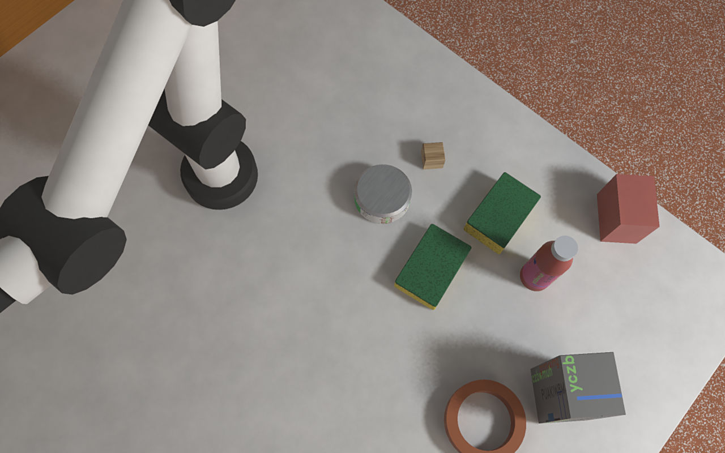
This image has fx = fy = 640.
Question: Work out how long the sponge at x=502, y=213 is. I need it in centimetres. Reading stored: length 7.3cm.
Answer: 7.3

